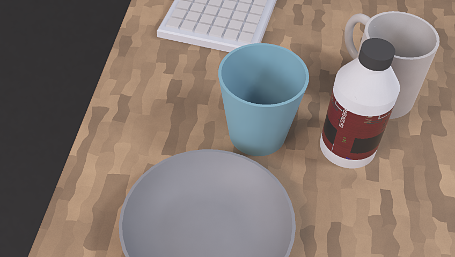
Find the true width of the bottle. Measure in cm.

5.8

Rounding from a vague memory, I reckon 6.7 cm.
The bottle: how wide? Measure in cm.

5.8

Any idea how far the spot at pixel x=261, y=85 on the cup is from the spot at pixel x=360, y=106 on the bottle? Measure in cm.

12.7

